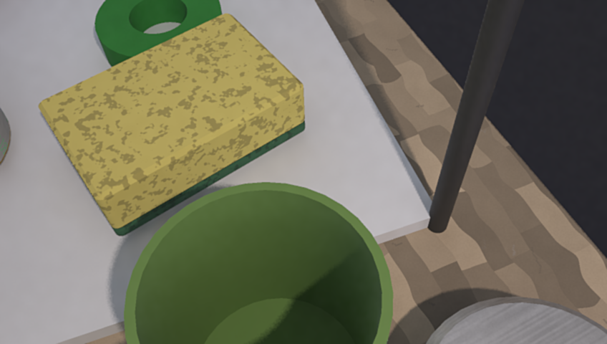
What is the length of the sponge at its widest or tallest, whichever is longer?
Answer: 10 centimeters.
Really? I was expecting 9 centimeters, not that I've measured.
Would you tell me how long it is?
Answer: 10 centimeters.
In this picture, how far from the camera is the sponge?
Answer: 25 centimeters.
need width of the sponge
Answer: 7 centimeters.
